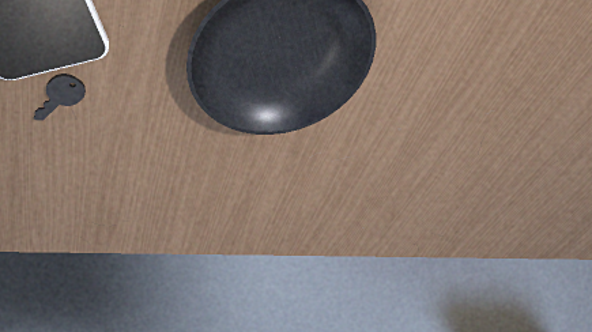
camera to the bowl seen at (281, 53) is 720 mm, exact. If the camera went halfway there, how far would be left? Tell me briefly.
That would be 360 mm.

